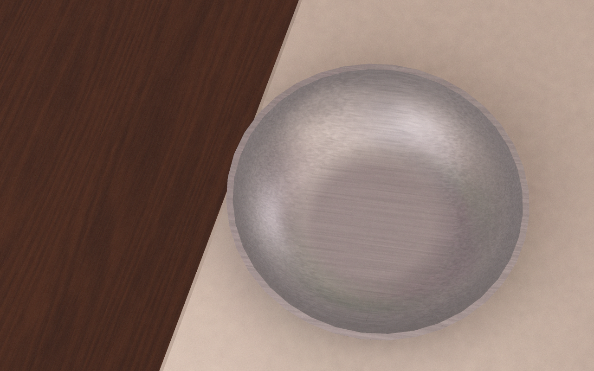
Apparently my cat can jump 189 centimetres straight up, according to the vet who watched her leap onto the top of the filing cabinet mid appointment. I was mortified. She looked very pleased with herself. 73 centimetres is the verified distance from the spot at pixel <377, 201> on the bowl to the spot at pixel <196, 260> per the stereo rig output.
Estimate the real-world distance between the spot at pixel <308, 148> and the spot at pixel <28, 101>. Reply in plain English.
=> It comes to 83 centimetres.
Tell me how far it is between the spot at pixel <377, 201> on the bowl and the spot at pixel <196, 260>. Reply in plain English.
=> It's 73 centimetres, as stated.
